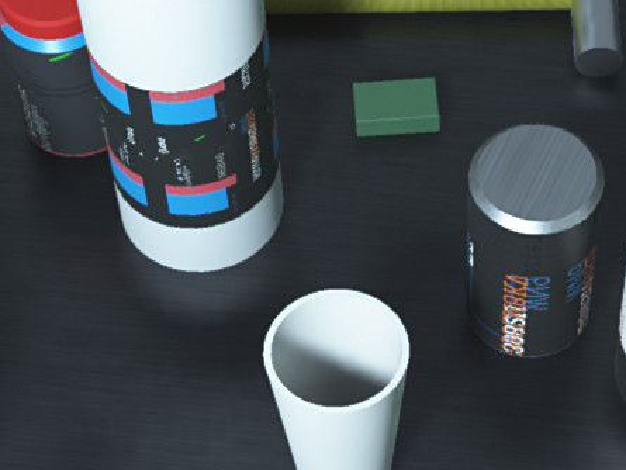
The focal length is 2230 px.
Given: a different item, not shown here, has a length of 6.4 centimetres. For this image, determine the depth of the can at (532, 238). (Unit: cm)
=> Depth: 106.4 cm.
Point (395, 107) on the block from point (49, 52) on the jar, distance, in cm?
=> ~19.6 cm
